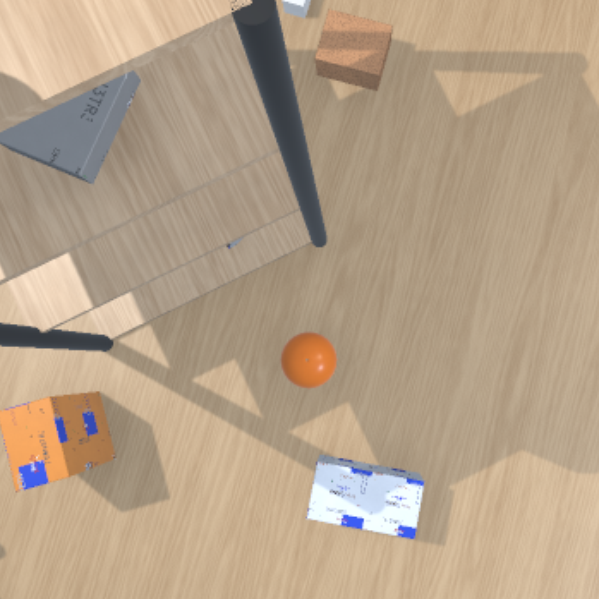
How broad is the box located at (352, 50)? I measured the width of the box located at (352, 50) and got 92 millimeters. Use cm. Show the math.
Physical size = 9.2 cm (as stated)
Answer: 9.2 cm
